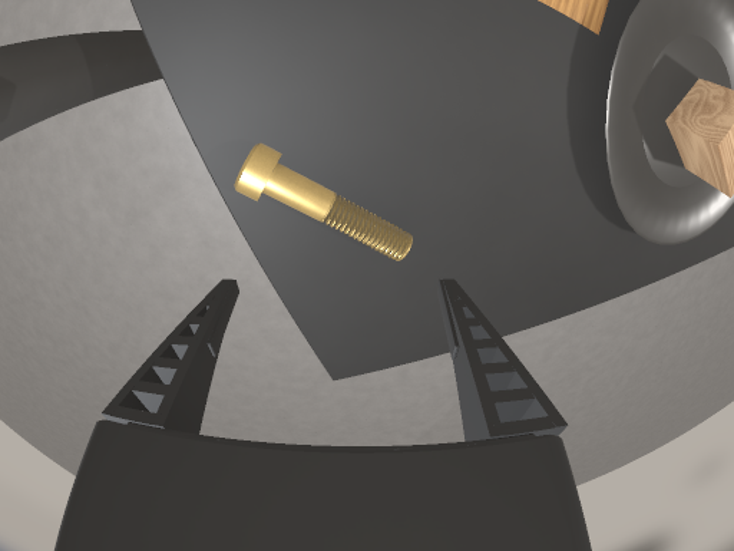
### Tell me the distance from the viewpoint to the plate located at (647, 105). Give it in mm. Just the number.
173

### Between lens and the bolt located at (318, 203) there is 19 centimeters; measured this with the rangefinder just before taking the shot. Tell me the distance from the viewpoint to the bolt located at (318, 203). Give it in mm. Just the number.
190

